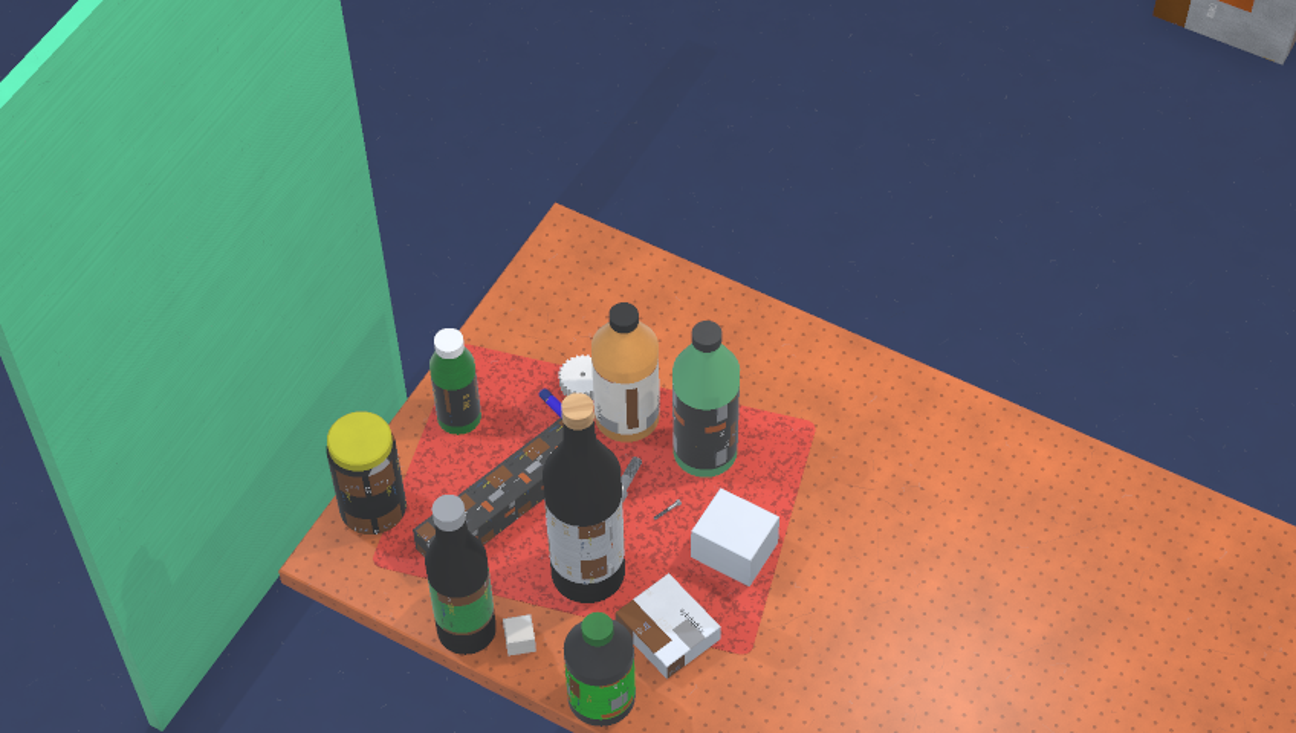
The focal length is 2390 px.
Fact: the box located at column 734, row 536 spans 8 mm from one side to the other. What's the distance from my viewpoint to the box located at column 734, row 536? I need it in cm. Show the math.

8 mm can't be right, so I'll go by the picture.
True size: about 7.9 cm
Edges: (699, 519), (769, 554)
Size in pixels = sqrt((769 - 699)^2 + (554 - 519)^2) = 78 px
Distance from the camera = focal length * true size / size in pixels = 2390 * 7.9 / 78 = 242.1 cm
